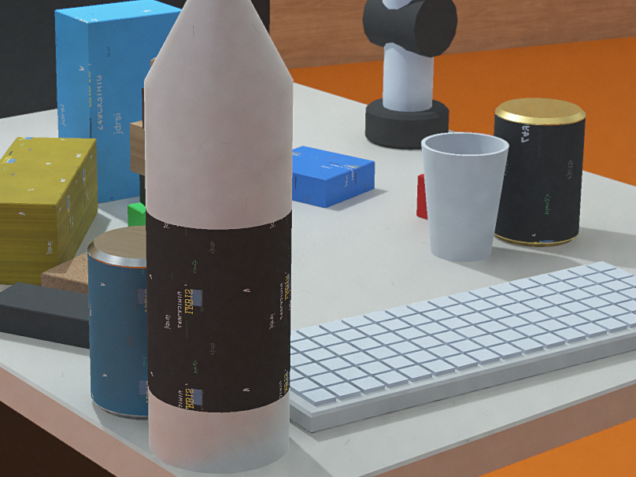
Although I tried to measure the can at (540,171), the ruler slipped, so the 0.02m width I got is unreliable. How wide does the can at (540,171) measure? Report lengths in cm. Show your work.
Depth ≈ 147.5 cm
Endpoints: (505, 171), (582, 174)
Size in the image = √((582 - 505)² + (174 - 171)²) = 77 px
Focal length ≈ 1800 px
True size = depth × size in the image / focal length = 147.5 × 77 / 1800 = 6.3 cm
